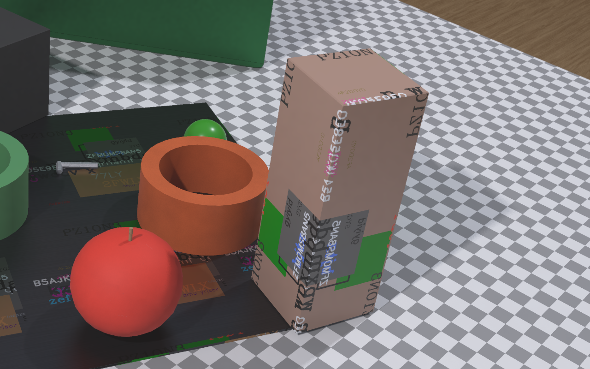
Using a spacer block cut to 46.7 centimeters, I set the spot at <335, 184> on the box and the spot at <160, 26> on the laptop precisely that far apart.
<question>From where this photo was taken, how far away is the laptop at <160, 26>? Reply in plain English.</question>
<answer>It's 103 centimeters away.</answer>
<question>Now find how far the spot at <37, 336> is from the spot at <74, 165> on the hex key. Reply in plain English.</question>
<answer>It comes to 21.6 centimeters.</answer>
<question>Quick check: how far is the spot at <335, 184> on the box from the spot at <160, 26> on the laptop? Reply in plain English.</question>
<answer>46.7 centimeters</answer>
